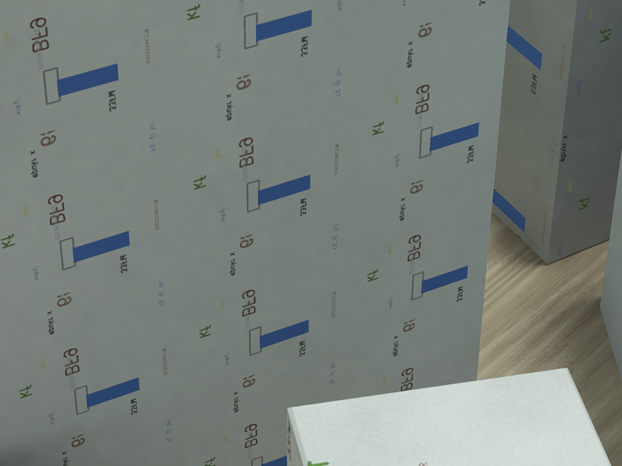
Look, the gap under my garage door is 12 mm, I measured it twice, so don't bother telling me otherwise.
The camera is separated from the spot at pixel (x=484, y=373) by 688 mm.
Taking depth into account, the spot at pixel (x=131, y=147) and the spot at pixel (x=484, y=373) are 249 mm apart.
